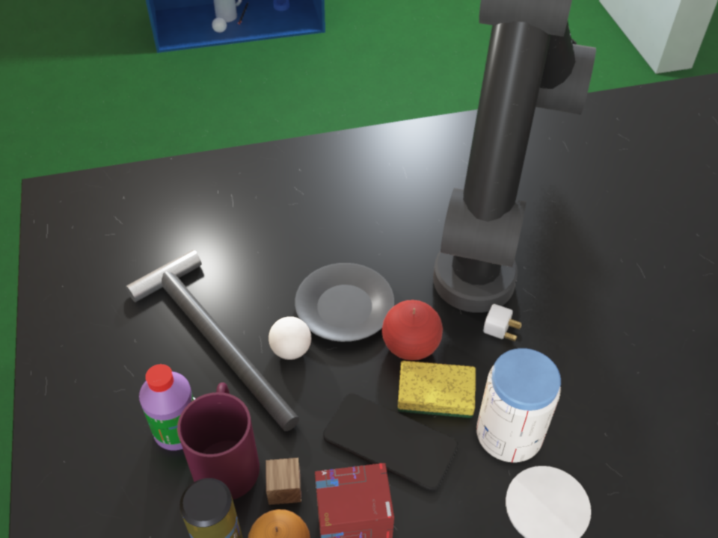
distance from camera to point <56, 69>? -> Looks like 254.3 centimetres.
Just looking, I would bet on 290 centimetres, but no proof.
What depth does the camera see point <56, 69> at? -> That's 254.3 centimetres.
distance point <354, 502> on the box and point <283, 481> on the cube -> It comes to 13.2 centimetres.
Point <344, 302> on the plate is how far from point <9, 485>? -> Roughly 92.9 centimetres.
